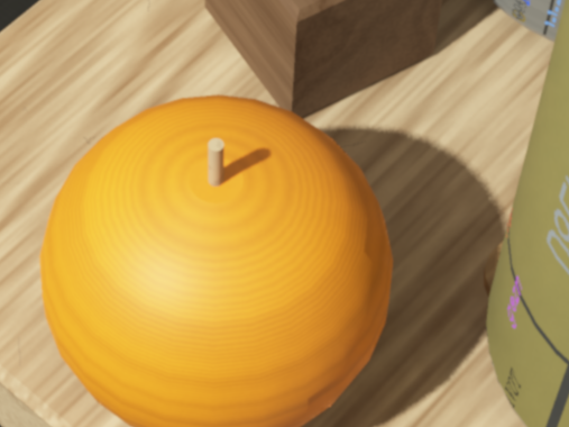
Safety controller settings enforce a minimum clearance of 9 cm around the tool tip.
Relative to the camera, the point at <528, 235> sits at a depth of 29 cm.
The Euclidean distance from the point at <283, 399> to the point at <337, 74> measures 9 cm.
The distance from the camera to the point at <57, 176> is 35 cm.
